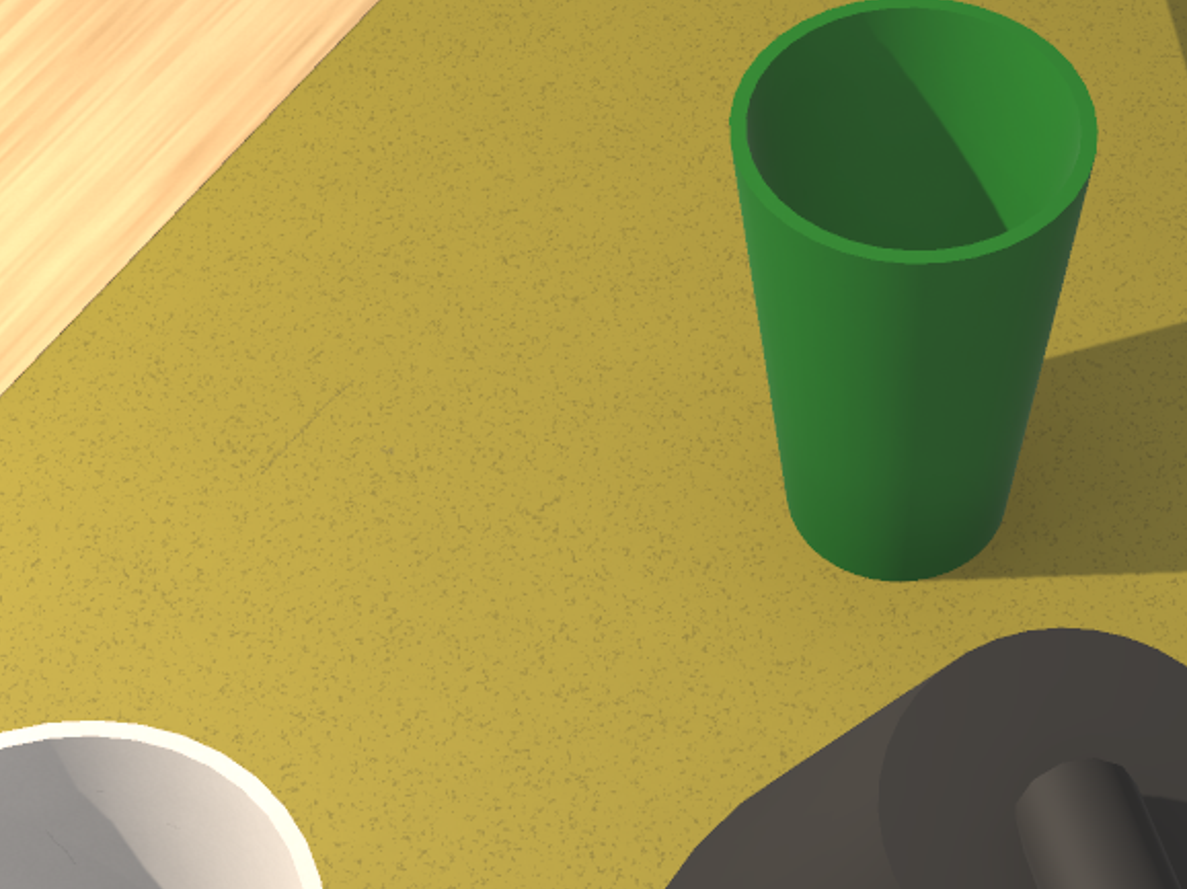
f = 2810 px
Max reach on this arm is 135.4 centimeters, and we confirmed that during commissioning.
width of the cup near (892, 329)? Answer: 5.7 centimeters.
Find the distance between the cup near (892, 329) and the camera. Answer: 50.1 centimeters.
